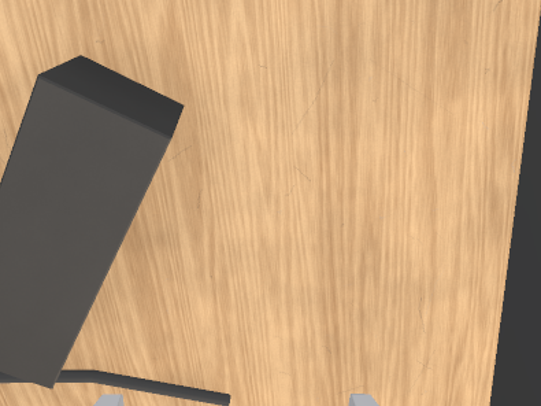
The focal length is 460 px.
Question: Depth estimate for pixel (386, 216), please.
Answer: around 21.8 cm

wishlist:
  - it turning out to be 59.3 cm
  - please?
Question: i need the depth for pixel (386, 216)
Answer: around 21.8 cm

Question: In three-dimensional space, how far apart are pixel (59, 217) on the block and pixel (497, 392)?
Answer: around 101.9 cm

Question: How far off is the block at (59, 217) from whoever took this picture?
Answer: around 15.5 cm

